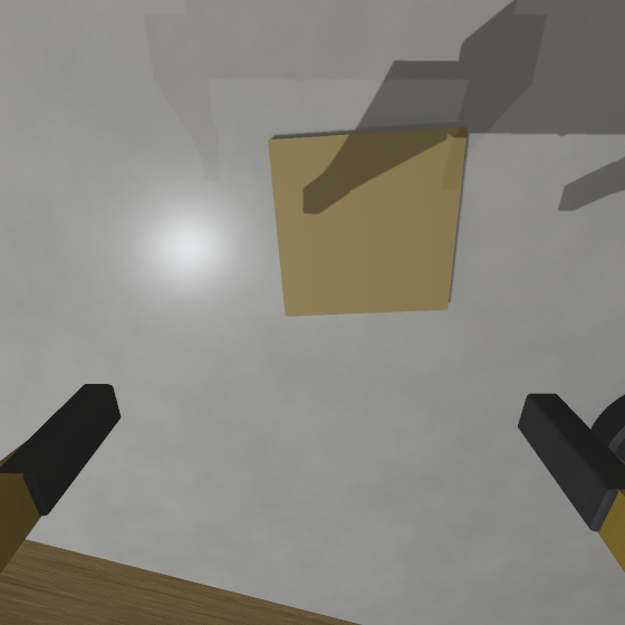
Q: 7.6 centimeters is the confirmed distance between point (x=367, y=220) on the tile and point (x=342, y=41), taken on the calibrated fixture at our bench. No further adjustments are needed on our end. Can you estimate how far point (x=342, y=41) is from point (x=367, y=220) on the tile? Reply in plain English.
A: No need to estimate: it's 7.6 centimeters.
